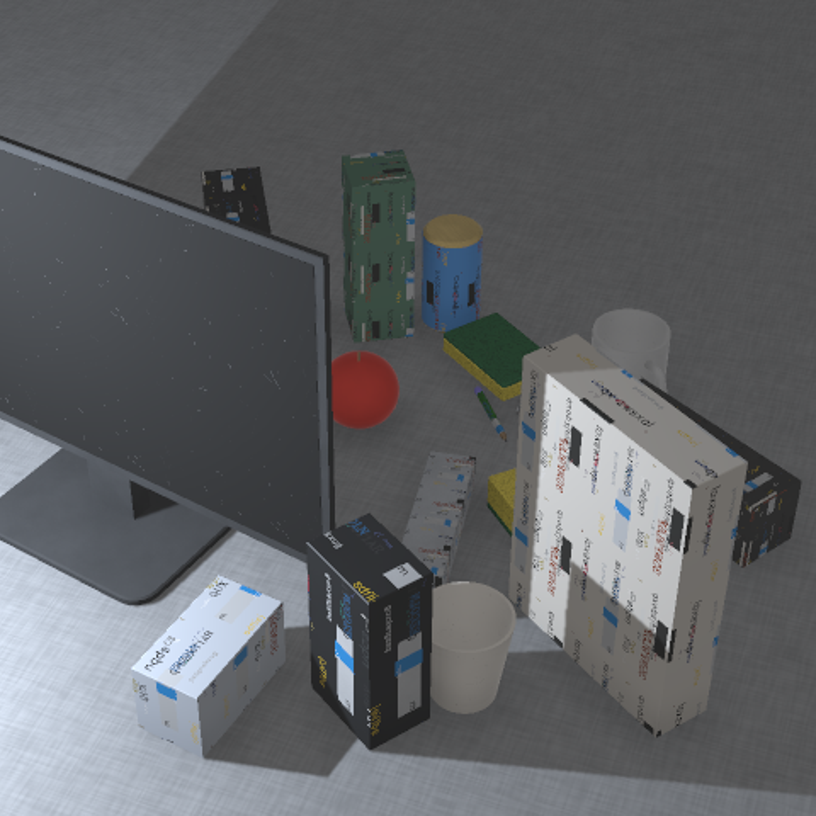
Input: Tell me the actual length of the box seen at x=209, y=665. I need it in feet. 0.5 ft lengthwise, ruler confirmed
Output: 0.5 ft
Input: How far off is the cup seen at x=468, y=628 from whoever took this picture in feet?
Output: 5 ft
